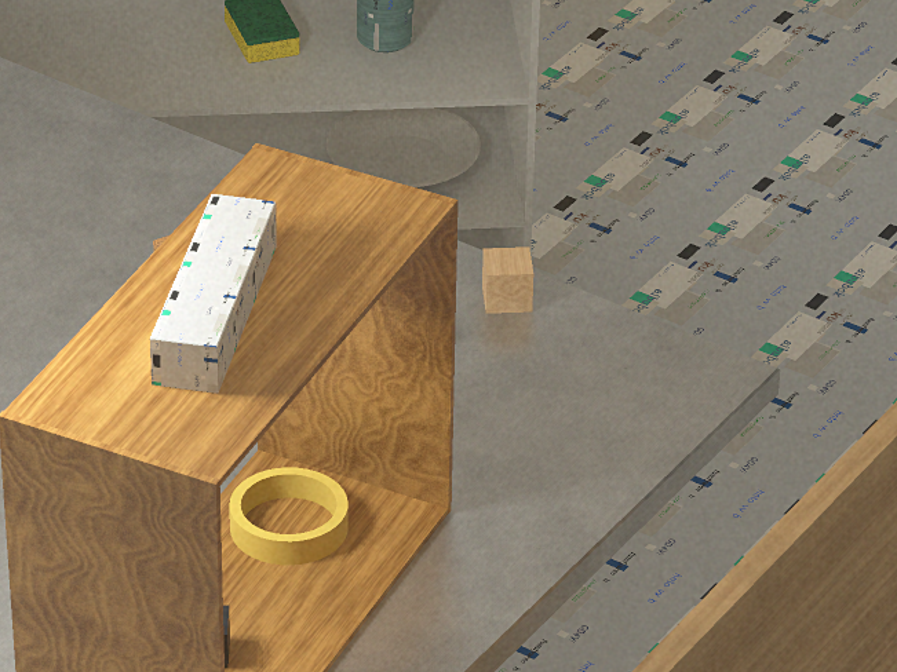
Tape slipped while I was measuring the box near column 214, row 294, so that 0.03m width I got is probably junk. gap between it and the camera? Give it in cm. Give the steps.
Real size ≈ 5.8 cm
Edges: (175, 278), (251, 308)
Apparent size = √((251 − 175)² + (308 − 278)²) = 82 px
Focal length ≈ 3870 px
Depth = focal length × real size ÷ apparent size = 3870 × 5.8 ÷ 82 = 273.7 cm
